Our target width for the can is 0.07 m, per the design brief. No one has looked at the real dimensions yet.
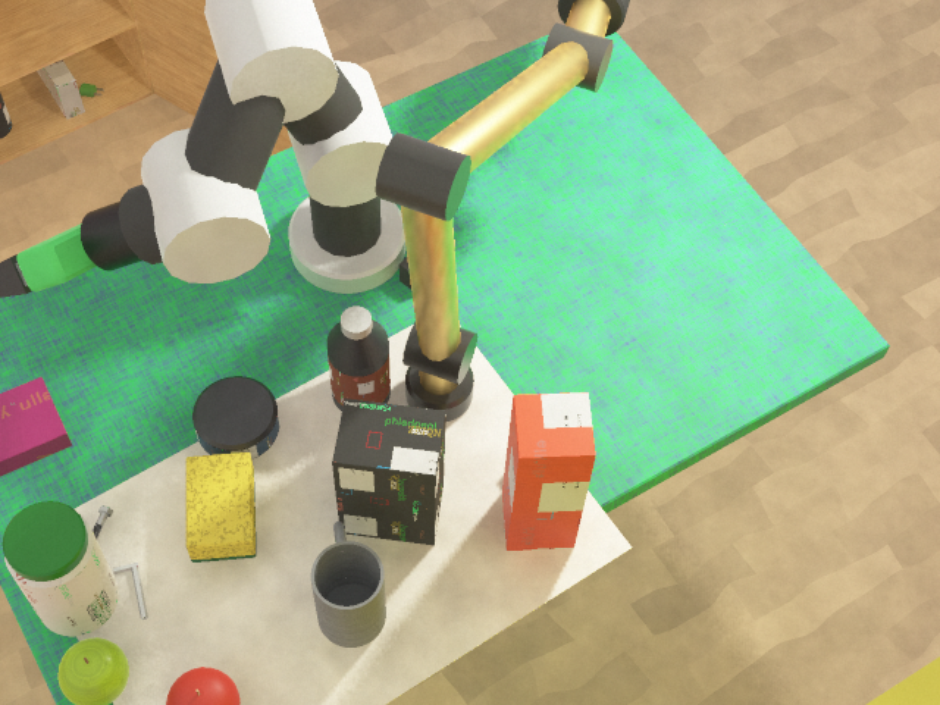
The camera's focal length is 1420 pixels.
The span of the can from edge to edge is 0.09 m.
